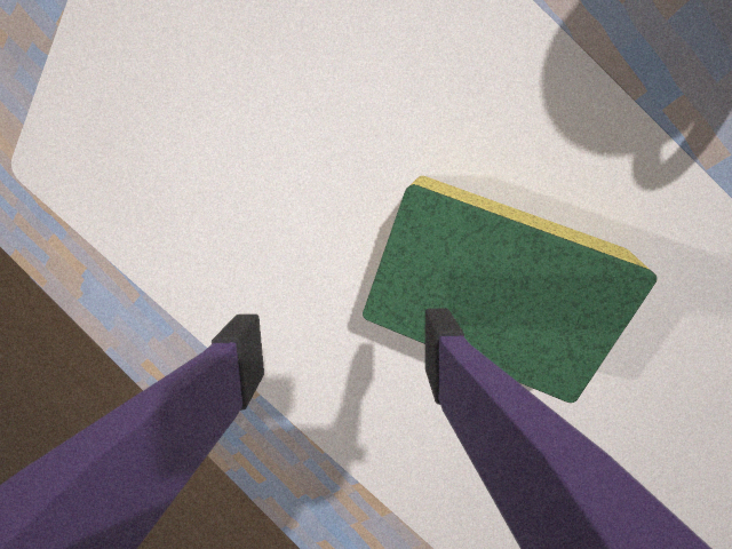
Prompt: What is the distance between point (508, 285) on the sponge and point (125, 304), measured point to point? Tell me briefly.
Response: Estimated: 271 mm.

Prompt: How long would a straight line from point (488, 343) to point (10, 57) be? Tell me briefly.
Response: Somewhere around 335 mm.

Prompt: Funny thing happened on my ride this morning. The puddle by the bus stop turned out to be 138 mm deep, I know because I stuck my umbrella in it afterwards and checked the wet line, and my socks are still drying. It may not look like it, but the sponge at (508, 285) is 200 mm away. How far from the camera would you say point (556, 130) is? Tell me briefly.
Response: Depth: 208 mm.

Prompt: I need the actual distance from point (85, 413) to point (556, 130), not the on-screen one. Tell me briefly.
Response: I get 1794 mm.

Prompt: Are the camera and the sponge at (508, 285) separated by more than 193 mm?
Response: yes

